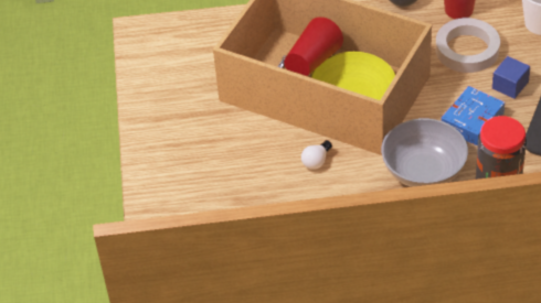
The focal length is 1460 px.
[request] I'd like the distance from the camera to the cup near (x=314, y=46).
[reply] 7.9 feet
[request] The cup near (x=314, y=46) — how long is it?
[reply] 0.4 feet
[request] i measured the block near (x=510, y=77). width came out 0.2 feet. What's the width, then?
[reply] 0.2 feet
